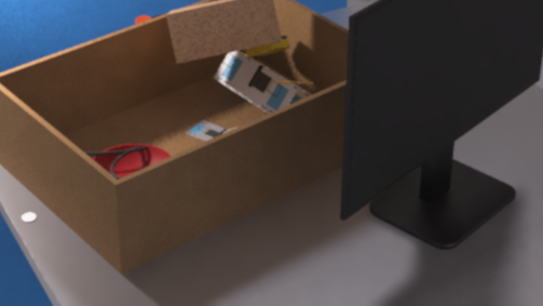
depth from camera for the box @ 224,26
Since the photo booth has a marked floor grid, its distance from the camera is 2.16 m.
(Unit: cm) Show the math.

Depth ≈ 216.0 cm (from the question)
So the depth is 216.0 cm.
